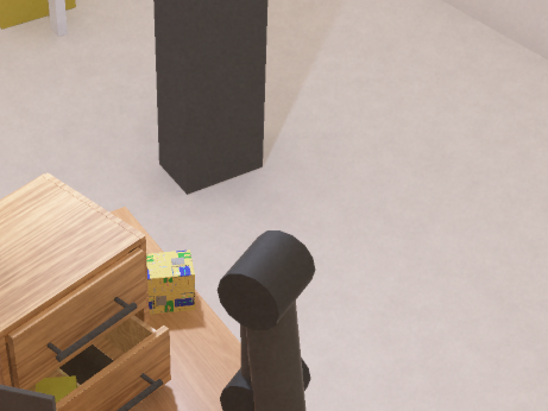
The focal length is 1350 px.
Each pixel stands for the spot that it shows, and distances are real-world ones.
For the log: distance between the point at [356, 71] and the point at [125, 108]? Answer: That's roughly 0.75 m.
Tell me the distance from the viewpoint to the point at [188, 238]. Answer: 3.65 m, roughly.
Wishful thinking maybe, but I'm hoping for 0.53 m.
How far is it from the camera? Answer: Looks like 3.65 m.
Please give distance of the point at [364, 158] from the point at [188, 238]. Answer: They're about 0.62 m apart.
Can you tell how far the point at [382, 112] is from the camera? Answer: That's 4.13 m.
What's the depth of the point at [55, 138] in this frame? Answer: I'd estimate 3.98 m.
